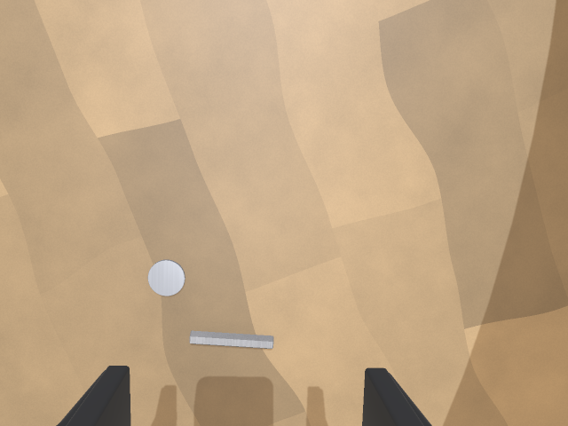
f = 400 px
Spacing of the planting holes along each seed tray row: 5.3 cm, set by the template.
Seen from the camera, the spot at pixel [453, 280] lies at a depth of 23.9 cm.
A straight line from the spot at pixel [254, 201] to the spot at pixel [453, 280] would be 12.6 cm long.
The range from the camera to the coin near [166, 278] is 22.3 cm.
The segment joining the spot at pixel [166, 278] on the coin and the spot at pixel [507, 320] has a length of 20.3 cm.
